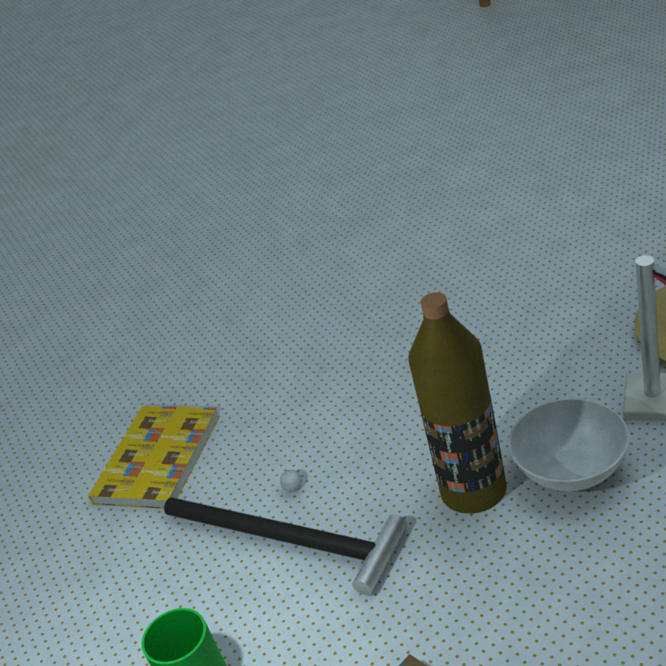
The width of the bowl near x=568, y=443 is 0.15 m.
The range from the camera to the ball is 1.45 m.
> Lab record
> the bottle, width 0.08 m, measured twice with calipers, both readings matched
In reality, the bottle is 0.08 m wide.
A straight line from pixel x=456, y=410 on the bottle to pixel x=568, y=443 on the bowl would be 0.22 m long.
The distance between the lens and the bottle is 1.18 m.
